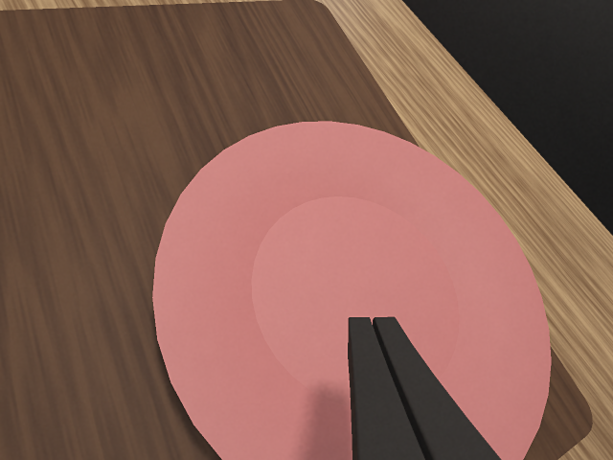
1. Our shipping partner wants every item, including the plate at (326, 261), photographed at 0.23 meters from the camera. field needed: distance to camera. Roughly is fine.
around 0.19 meters
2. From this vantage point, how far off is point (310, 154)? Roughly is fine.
around 0.21 meters
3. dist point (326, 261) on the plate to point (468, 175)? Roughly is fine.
around 0.12 meters
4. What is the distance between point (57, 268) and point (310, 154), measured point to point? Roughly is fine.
around 0.12 meters
